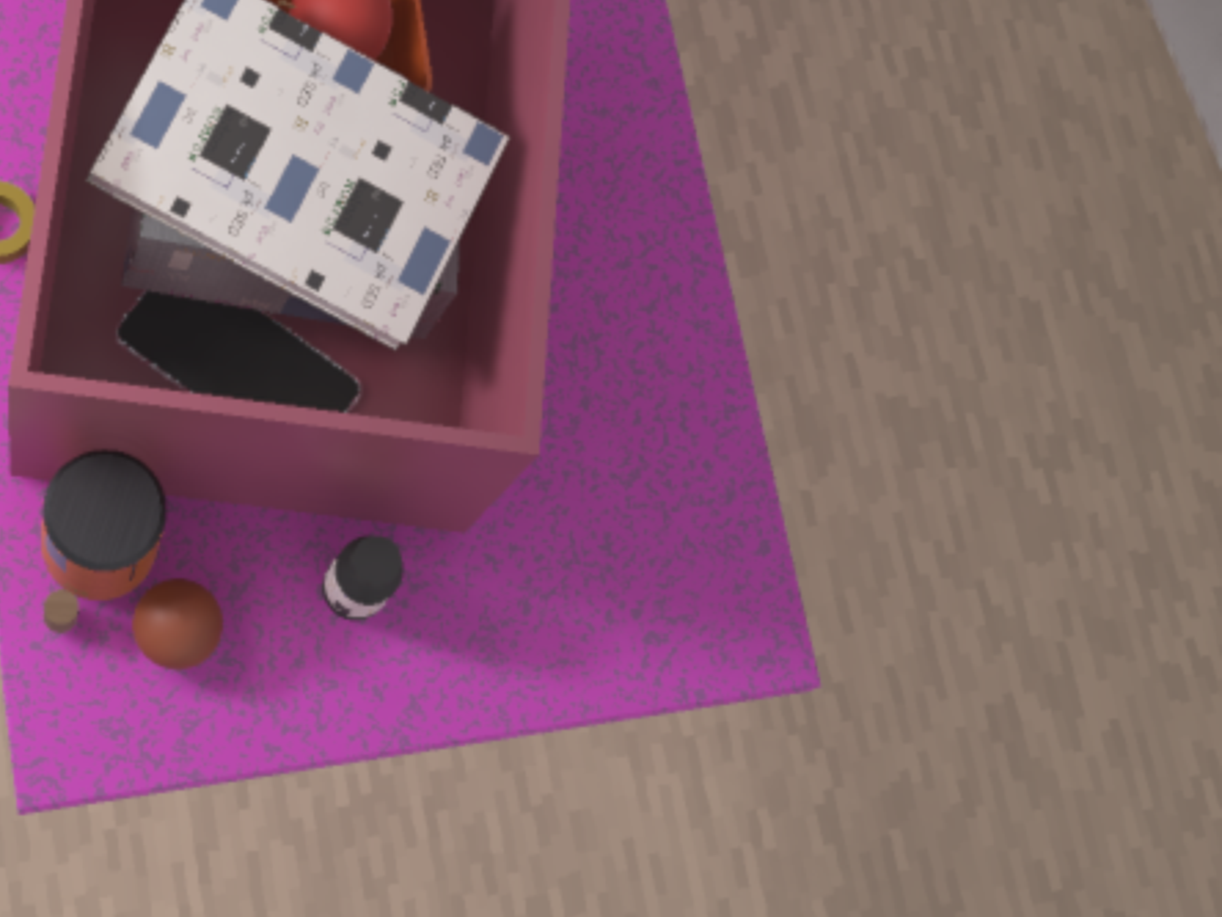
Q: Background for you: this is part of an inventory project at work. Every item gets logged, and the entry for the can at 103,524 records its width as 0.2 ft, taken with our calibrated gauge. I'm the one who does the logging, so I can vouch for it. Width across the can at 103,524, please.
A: 0.2 ft
